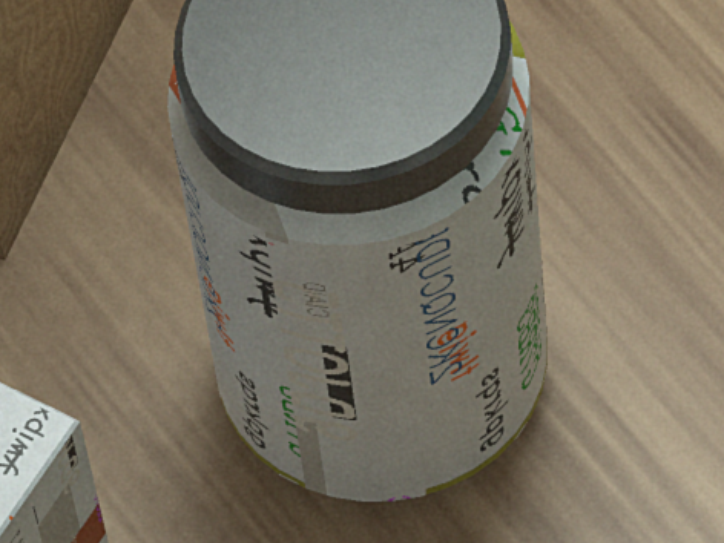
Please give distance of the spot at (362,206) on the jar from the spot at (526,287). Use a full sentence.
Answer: The direct distance between the spot at (362,206) on the jar and the spot at (526,287) works out to 7.6cm.
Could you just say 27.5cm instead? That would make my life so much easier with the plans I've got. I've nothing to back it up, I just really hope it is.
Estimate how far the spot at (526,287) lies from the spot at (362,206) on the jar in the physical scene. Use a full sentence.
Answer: Measured in 3D, the distance from the spot at (362,206) on the jar to the spot at (526,287) is 7.6cm.
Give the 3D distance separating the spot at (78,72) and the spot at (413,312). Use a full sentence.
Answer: The straight-line distance between the spot at (78,72) and the spot at (413,312) is 15.8cm.
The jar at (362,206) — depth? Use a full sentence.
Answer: Relative to the camera, the jar at (362,206) sits at a depth of 99.7cm.
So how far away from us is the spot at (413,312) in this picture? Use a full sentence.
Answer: The spot at (413,312) is at a depth of 102.9cm.
